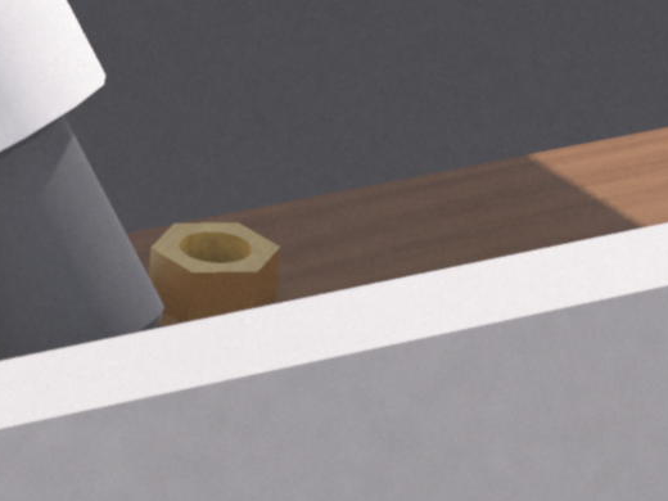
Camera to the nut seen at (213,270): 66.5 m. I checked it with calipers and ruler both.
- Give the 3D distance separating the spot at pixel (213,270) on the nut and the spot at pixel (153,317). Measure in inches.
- 20.4 in
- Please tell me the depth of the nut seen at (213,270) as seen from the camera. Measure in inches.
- 66.5 m can't be right. It looks like about 66.5 in.
